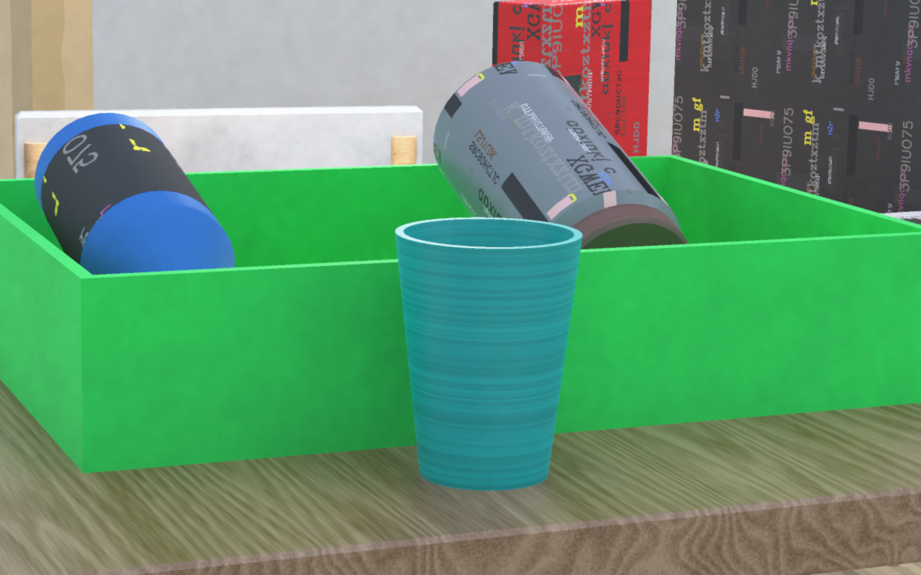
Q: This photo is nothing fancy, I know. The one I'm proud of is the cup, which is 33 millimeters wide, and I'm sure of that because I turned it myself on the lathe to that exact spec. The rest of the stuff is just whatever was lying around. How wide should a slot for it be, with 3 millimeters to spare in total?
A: Going by the figure you gave, it's 36 millimeters.
